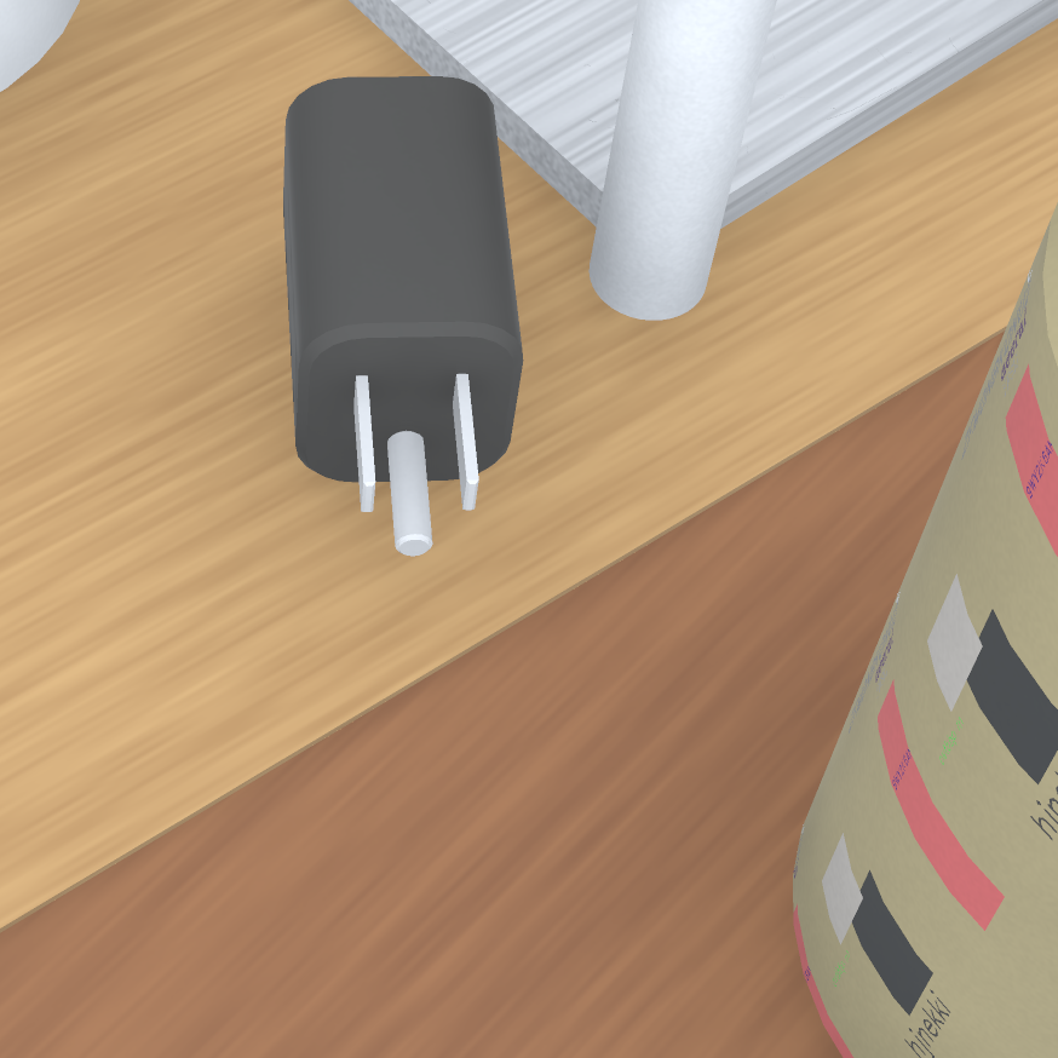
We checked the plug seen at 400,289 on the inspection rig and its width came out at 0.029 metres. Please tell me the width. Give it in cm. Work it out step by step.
Physical size ≈ 2.9 cm (as stated)
Answer: 2.9 cm
